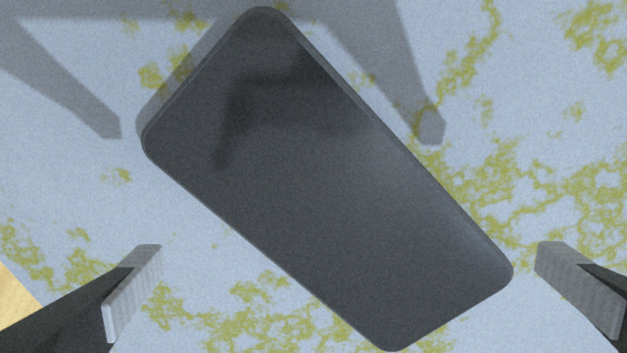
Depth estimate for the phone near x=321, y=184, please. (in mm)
Around 137 mm.
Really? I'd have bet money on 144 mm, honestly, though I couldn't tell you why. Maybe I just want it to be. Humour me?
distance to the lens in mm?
Around 137 mm.
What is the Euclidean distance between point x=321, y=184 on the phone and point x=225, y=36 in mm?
Around 60 mm.
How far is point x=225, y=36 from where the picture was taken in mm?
Around 118 mm.
